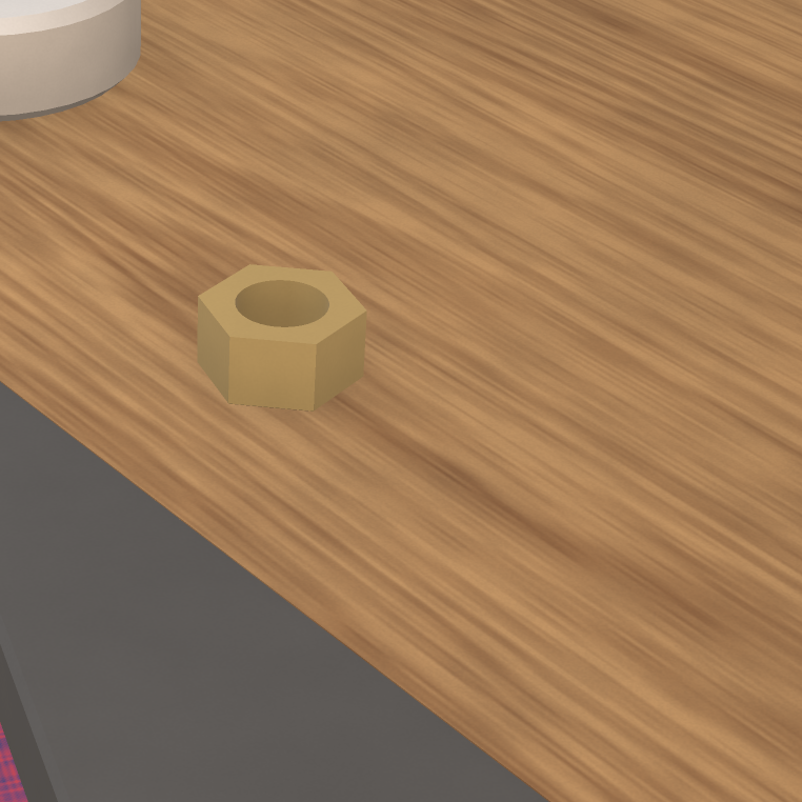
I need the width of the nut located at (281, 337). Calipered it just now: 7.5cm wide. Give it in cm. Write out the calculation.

Physical size = 7.5 cm, as given
So the width is 7.5 cm.
